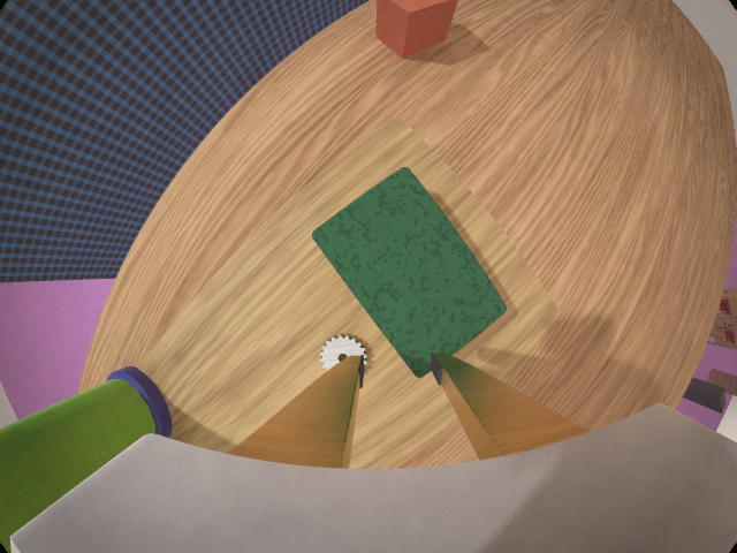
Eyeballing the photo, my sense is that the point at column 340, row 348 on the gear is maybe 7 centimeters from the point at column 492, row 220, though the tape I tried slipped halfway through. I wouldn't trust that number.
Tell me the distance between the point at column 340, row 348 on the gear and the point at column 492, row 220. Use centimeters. around 15 centimeters
